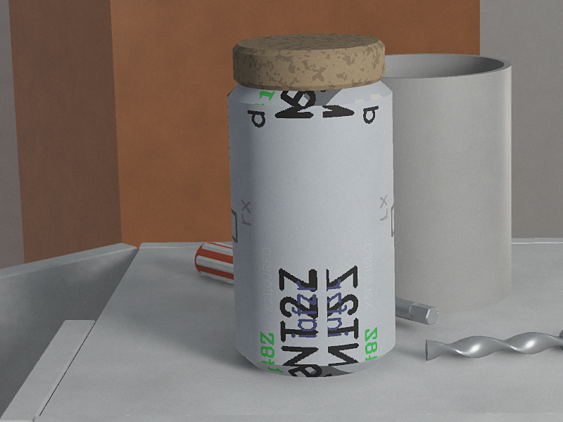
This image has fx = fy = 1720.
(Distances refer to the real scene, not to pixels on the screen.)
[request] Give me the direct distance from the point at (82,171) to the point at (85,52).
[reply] 19.2 centimetres
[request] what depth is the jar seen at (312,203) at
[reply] 63.7 centimetres
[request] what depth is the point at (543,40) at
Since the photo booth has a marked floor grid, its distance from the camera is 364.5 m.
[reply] It looks closer to 364.5 centimetres, so I'd double-check that 364.5 m.
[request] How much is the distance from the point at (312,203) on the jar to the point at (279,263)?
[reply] 2.7 centimetres
